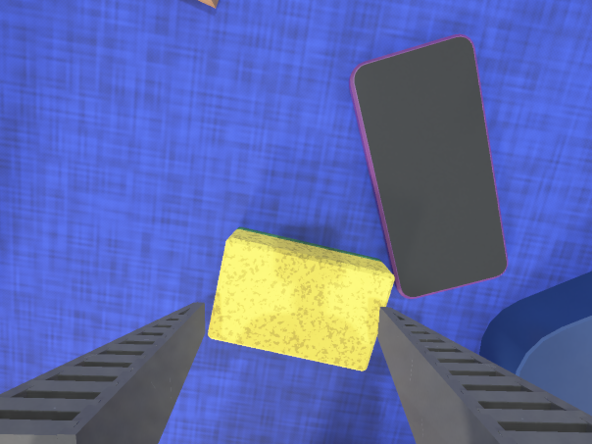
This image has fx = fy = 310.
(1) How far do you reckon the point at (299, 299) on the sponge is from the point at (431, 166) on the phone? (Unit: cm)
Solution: 10.7 cm.
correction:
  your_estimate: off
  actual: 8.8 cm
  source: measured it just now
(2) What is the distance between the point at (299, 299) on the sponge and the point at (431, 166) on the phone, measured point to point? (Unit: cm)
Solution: 8.8 cm.
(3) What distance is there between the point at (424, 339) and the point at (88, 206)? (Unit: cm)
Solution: 16.4 cm.
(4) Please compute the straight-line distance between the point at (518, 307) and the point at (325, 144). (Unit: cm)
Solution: 13.2 cm.
